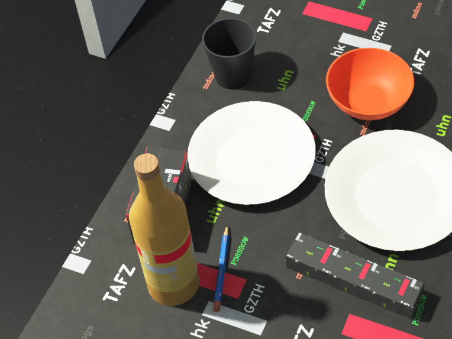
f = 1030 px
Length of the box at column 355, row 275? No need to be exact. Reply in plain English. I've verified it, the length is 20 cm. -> 20 cm end to end.
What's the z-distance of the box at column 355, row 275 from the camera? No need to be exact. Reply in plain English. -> 146 cm from the camera.
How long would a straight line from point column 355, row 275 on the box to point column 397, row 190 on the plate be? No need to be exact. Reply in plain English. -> It comes to 18 cm.
